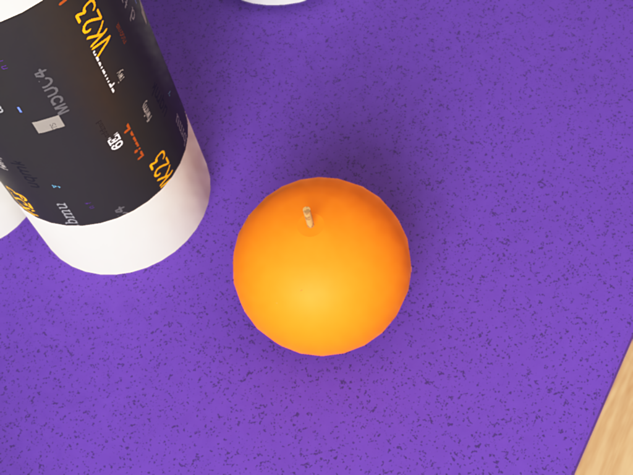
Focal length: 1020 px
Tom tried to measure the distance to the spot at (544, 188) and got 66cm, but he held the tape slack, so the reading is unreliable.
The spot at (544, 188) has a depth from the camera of 41.1cm.
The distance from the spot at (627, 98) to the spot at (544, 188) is 5.7cm.
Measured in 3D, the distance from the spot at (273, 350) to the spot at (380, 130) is 10.9cm.
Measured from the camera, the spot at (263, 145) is 44cm away.
